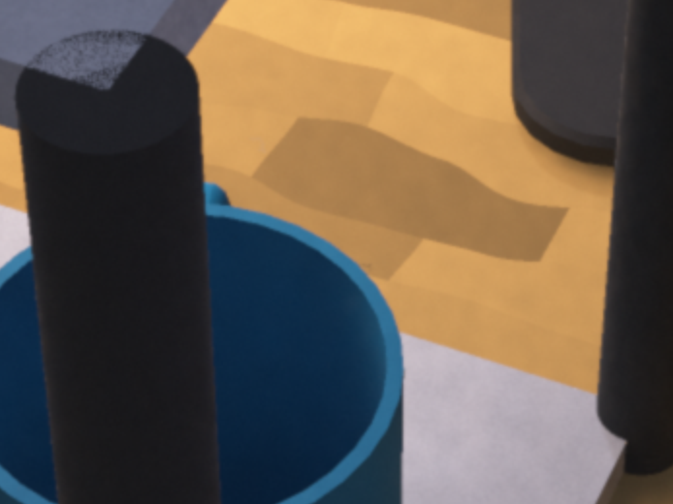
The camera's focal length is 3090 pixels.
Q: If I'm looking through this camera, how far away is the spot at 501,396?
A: about 0.695m
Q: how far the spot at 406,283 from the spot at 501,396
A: about 0.051m
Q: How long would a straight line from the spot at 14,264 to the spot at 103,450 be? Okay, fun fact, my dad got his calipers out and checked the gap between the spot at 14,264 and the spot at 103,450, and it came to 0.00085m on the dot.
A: About 0.207m, going by the photo. Is 0.00085m a typo?
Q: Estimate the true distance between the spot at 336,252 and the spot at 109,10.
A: about 0.227m
